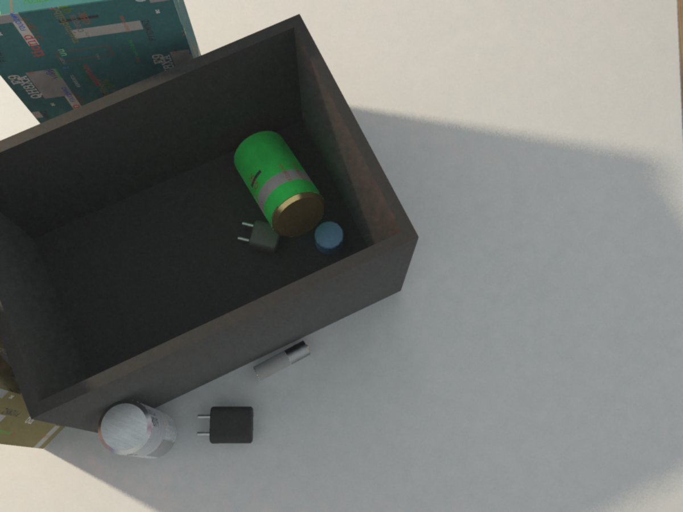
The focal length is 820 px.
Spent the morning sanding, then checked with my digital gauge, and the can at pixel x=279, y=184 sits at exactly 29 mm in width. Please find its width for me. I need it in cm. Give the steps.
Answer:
Physical span = 2.9 cm (as stated)
So the width is 2.9 cm.
